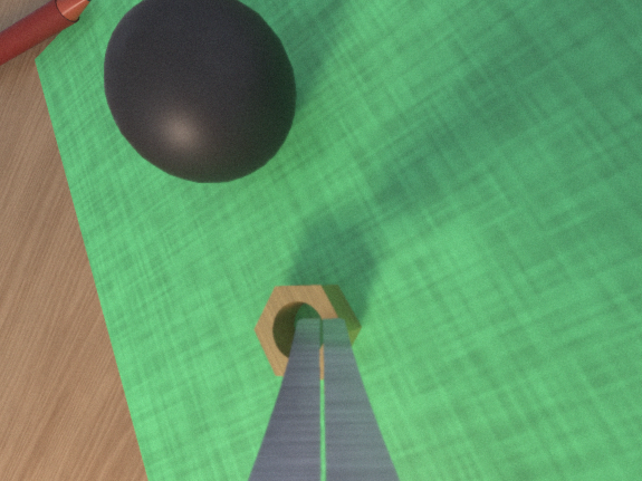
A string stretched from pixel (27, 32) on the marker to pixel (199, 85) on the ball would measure 207 millimeters.
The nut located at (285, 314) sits 147 millimeters from the camera.
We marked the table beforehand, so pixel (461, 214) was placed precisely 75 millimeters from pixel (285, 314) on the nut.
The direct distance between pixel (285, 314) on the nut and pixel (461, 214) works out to 75 millimeters.
